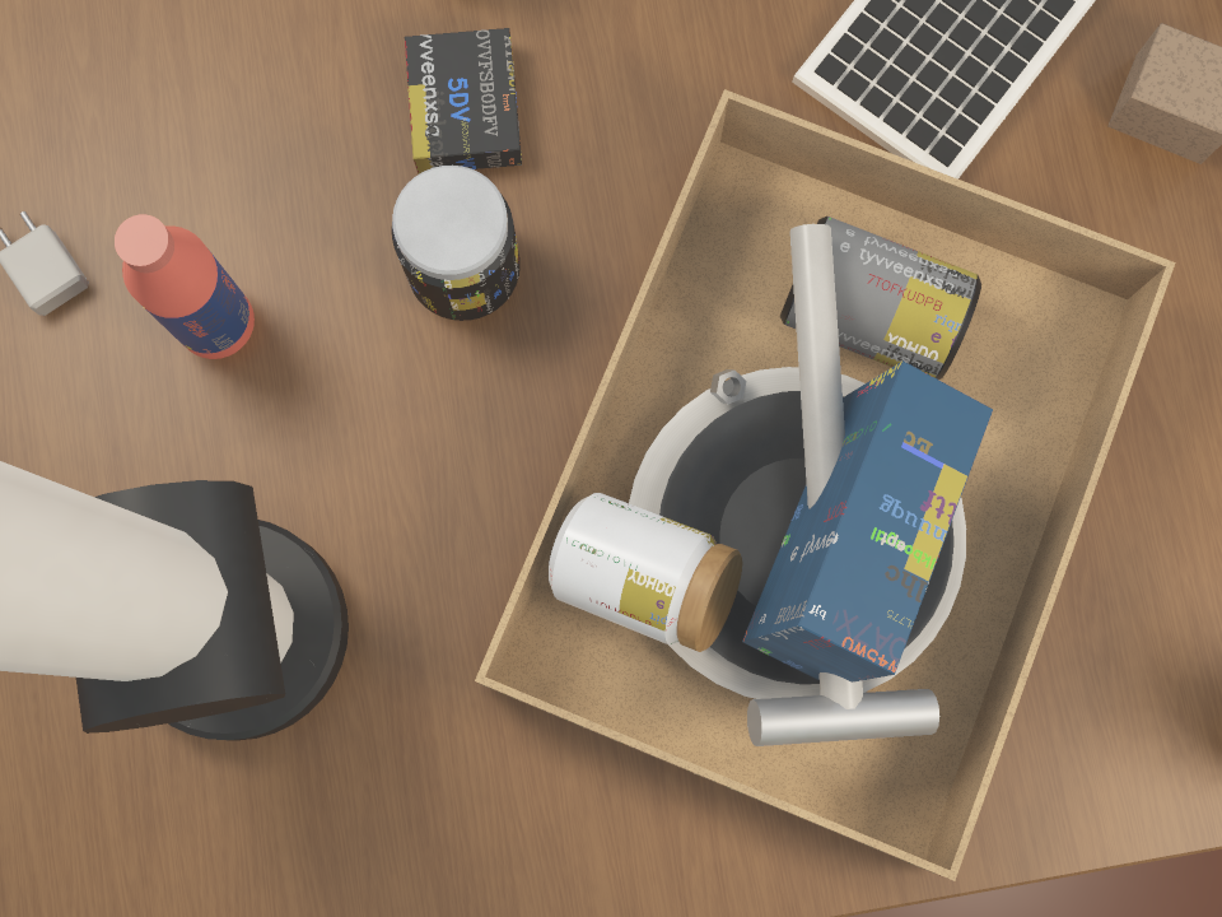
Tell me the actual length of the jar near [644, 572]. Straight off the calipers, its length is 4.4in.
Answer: 4.4in.
